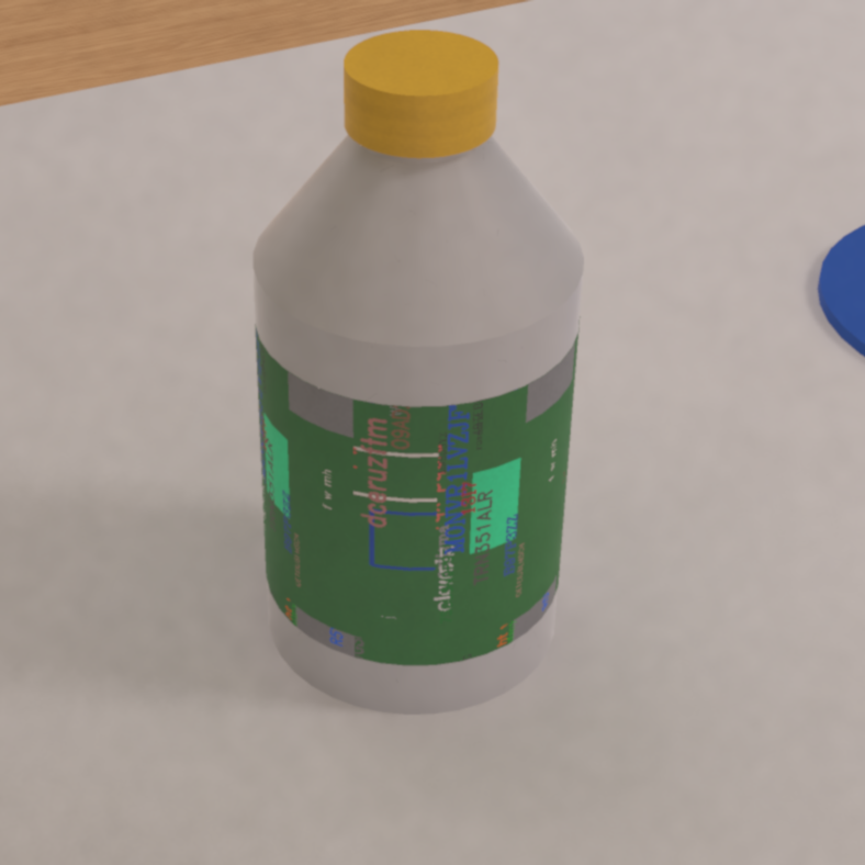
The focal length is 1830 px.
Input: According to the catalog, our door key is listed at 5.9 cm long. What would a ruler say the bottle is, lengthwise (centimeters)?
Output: Approximately 15 cm
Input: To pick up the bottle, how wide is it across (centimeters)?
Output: Approximately 6.5 cm
